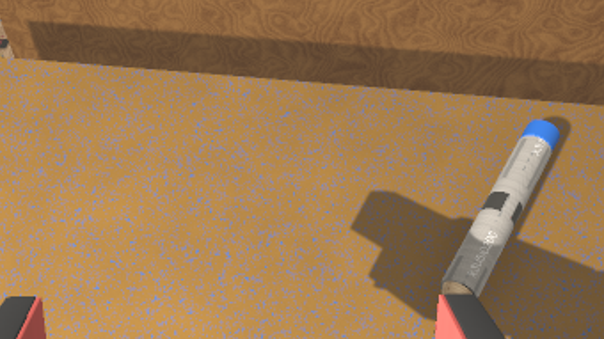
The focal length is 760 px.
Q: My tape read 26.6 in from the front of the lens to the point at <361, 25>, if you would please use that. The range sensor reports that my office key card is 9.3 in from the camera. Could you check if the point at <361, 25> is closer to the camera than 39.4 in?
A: yep
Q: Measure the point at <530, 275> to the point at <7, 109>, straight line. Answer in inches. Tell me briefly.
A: It comes to 8.1 in.
